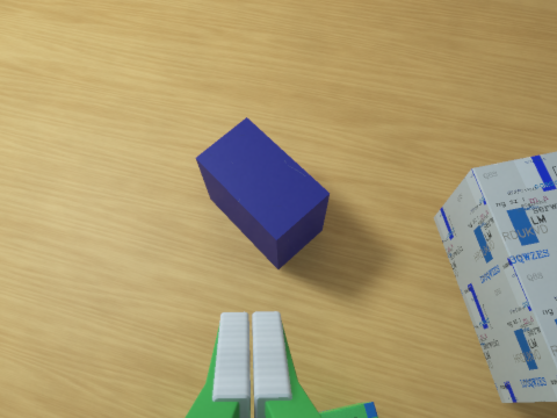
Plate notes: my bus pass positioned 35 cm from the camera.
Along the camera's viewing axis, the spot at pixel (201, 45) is 42.4 cm out.
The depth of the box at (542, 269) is 25.9 cm.
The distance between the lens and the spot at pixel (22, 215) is 36.2 cm.
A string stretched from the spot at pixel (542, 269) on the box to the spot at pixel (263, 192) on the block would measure 15.8 cm.
